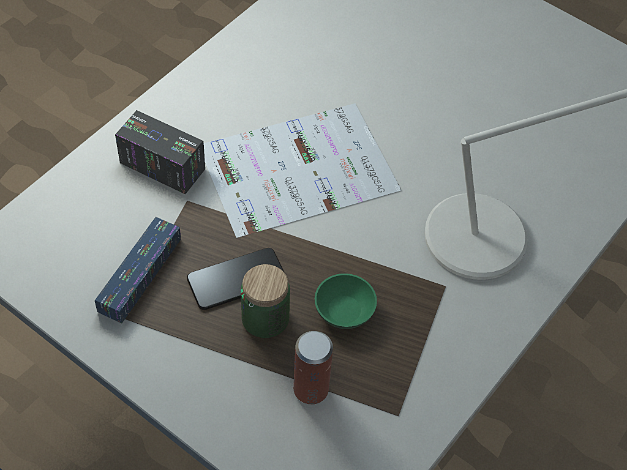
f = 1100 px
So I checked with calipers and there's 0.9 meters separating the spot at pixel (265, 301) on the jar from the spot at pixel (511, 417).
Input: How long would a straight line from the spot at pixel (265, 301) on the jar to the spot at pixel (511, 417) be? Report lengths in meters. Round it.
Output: Going straight from the spot at pixel (265, 301) on the jar to the spot at pixel (511, 417) covers 0.9 meters.
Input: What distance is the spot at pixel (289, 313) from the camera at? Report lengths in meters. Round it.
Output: The camera depth at the spot at pixel (289, 313) is 1.7 meters.
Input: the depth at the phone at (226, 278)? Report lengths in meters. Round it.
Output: The z-distance from the camera to the phone at (226, 278) is 1.8 meters.
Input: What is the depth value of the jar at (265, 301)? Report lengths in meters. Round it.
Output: The jar at (265, 301) is at a depth of 1.6 meters.
